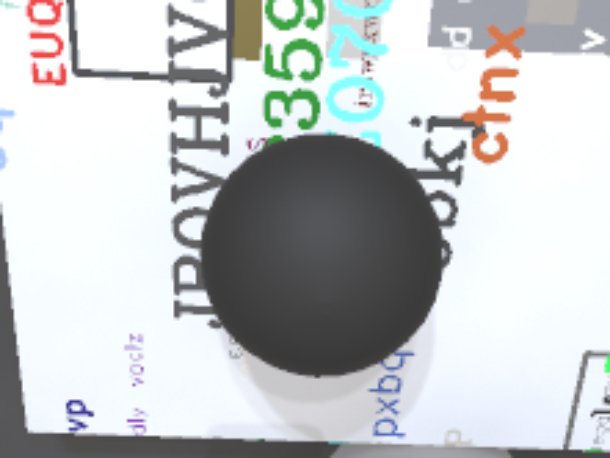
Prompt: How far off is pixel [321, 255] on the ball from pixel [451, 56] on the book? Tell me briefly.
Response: Around 3 in, point to point.

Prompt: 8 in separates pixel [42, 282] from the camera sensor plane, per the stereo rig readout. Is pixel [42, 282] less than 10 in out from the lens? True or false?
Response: True.

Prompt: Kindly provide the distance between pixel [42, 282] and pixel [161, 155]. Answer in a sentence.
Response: I get 2 in.

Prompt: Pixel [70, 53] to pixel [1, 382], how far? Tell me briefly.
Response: 5 in

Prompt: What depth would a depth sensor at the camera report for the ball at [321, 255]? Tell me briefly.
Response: 6 in.

